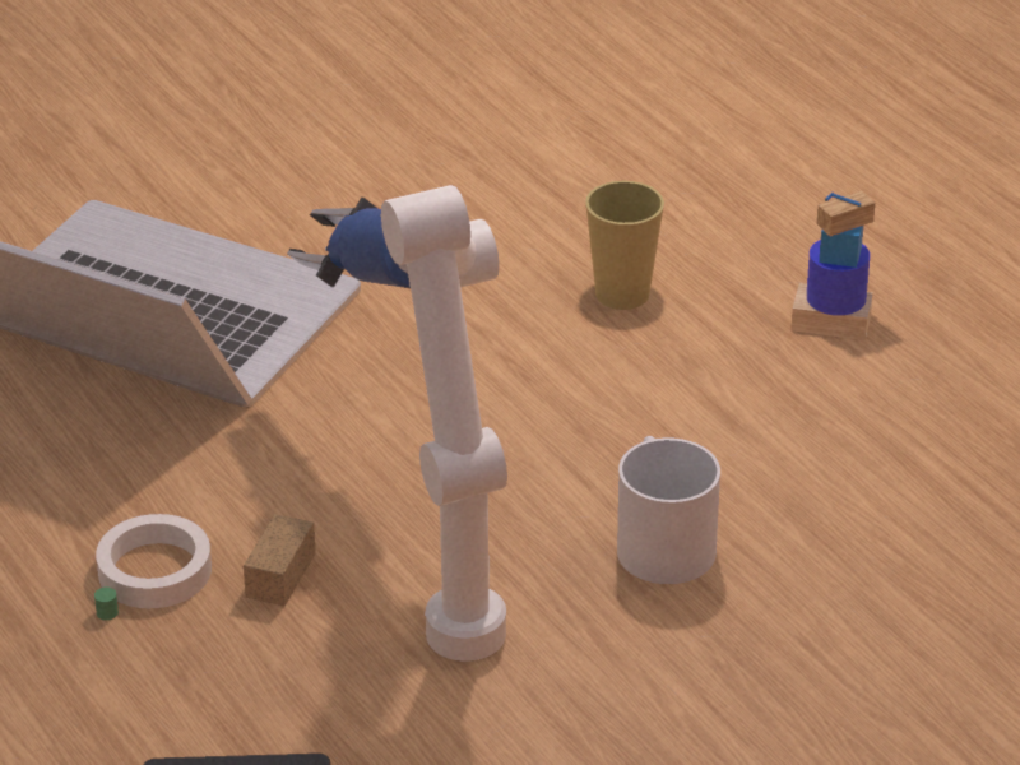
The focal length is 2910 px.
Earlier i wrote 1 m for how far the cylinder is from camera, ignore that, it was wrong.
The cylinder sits 2.86 m from the camera.
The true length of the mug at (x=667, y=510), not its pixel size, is 0.13 m.
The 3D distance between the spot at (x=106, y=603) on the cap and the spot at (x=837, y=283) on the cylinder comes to 0.79 m.
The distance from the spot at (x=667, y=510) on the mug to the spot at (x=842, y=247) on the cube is 0.42 m.
